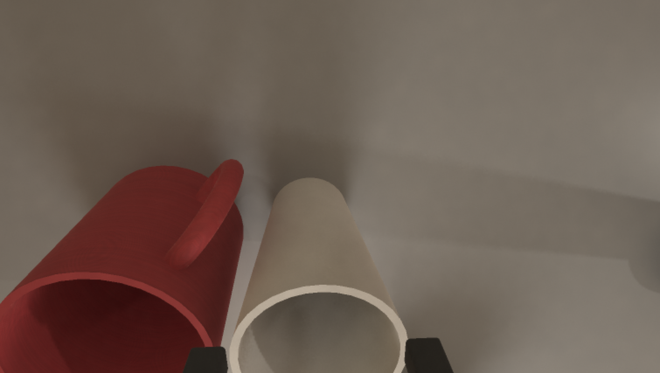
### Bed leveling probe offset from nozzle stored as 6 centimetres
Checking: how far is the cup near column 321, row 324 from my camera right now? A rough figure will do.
20 centimetres

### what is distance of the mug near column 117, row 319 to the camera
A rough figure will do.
22 centimetres

